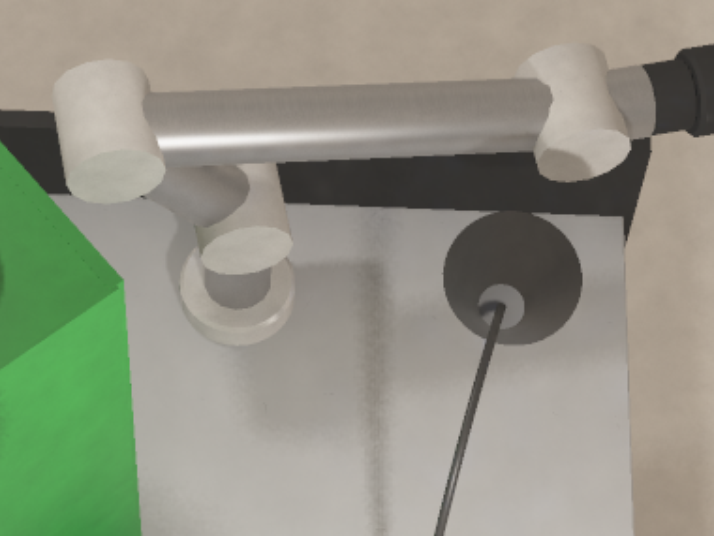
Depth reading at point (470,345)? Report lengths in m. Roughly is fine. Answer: 2.6 metres.
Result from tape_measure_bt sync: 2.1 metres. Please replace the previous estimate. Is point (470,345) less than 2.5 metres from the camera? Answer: Yes.
